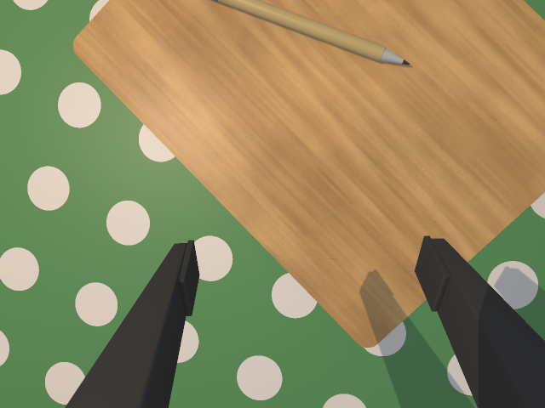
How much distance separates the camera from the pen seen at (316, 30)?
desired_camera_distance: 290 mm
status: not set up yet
222 mm.
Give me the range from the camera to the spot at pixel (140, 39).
239 mm.
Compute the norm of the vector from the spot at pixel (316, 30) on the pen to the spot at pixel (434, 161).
100 mm.
